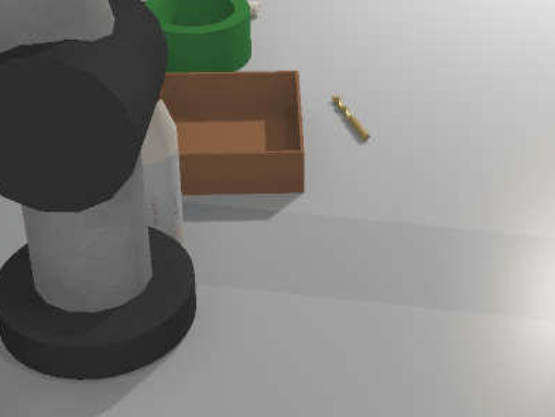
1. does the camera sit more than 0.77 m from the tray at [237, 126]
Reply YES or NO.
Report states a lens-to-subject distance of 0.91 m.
YES
